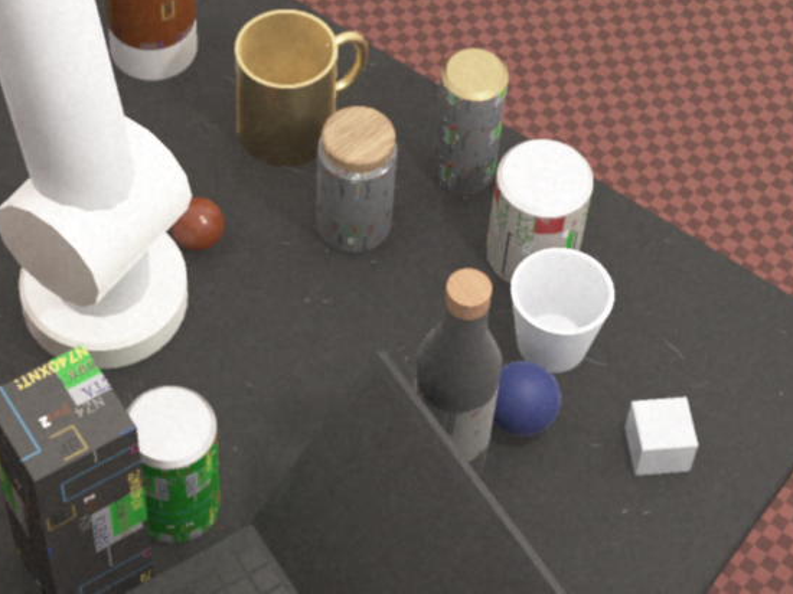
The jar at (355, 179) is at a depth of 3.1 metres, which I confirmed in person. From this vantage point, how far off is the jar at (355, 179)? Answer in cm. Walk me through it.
Distance from the camera ≈ 310.0 cm (your figure)
There's nothing to calculate: the depth is 310.0 cm.
